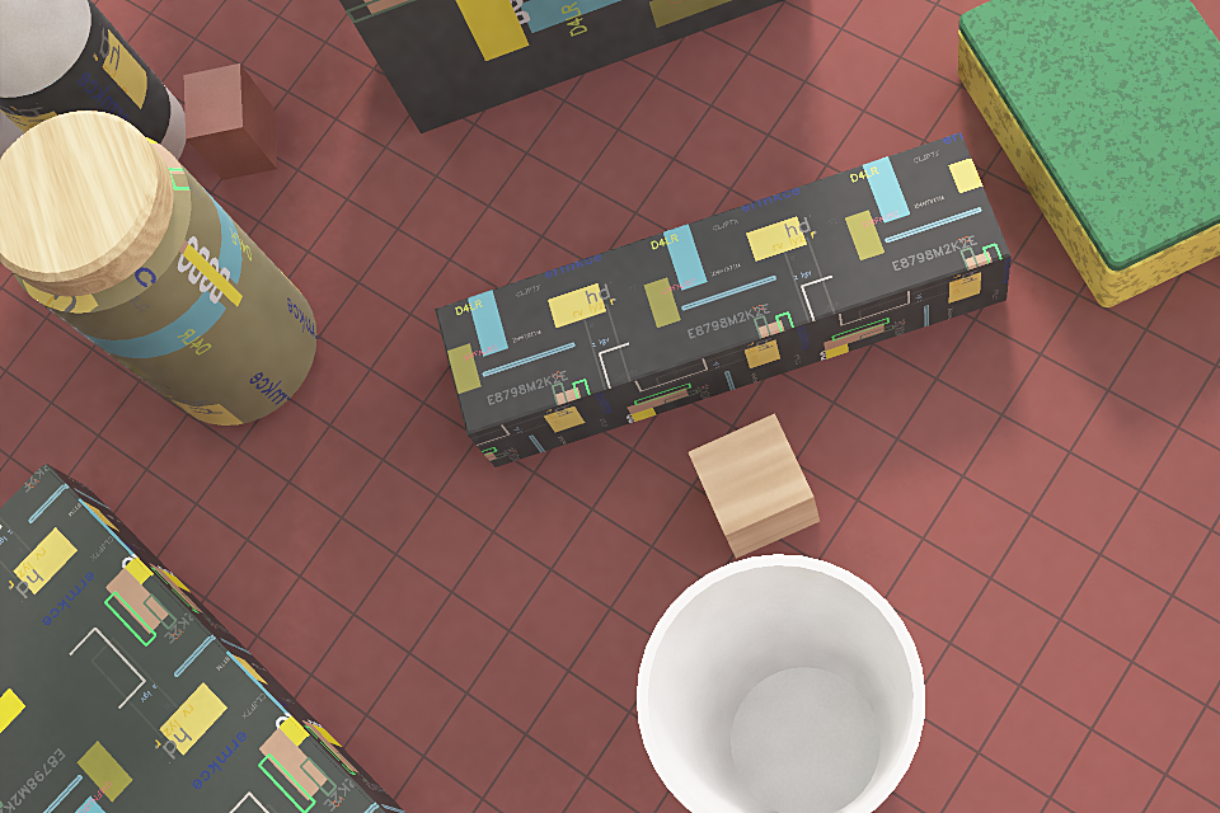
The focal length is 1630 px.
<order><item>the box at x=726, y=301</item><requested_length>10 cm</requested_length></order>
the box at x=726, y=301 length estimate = 18.4 cm
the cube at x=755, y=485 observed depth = 51.9 cm
